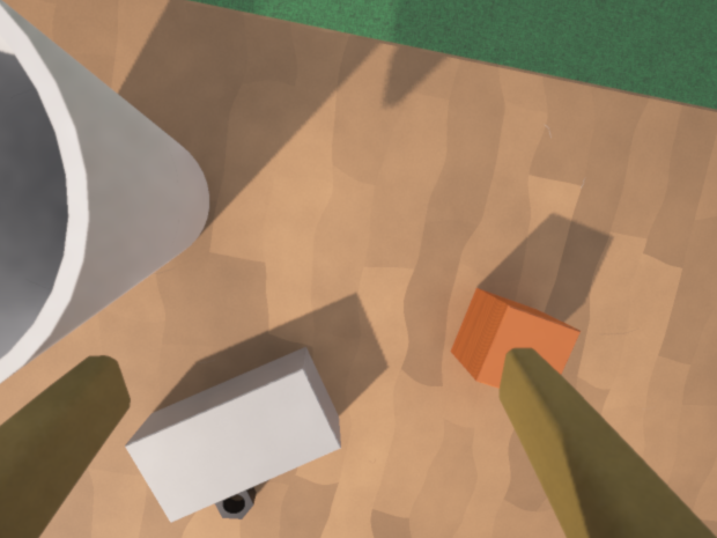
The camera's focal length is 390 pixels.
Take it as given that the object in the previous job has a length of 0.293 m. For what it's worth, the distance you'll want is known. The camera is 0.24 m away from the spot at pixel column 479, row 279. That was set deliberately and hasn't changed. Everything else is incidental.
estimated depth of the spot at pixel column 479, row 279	0.24 m
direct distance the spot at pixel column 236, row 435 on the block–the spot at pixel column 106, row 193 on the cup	0.16 m
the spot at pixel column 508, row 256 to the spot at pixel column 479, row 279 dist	0.023 m
